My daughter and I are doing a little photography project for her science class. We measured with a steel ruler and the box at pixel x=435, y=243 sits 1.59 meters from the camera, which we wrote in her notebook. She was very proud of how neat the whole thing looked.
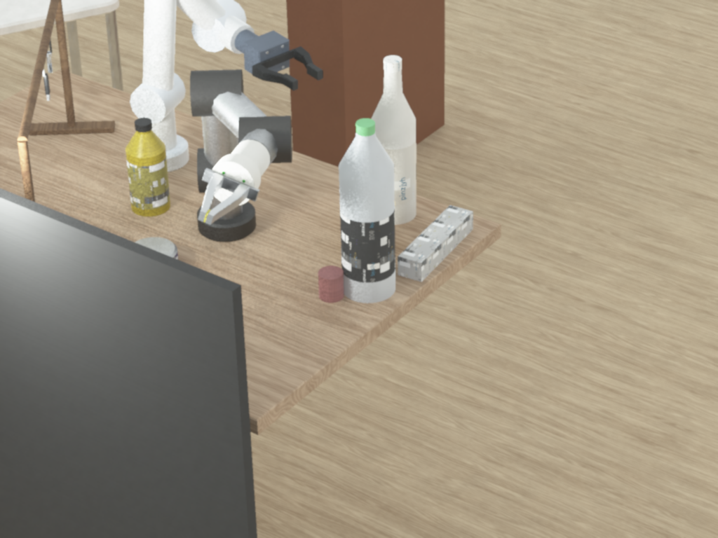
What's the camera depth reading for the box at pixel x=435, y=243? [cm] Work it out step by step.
Distance from the camera: about 159.0 cm (your figure)
There's nothing to calculate: the depth is 159.0 cm.
